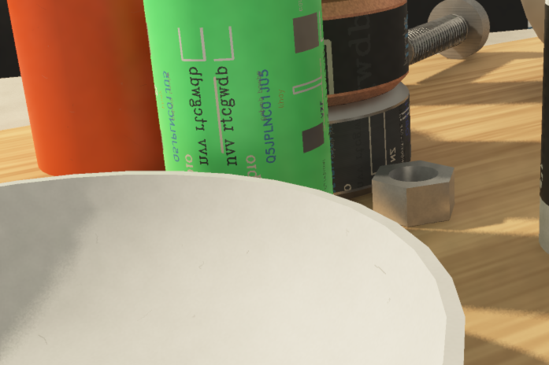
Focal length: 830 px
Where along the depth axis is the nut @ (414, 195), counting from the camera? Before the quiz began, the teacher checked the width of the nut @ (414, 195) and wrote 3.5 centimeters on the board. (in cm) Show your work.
Actual size = 3.5 cm (your figure)
Edge pixels: (372, 193), (454, 193)
Apparent size = 454 - 372 = 82 px
Depth = focal length * actual size / apparent size = 830 * 3.5 / 82 = 35.4 cm
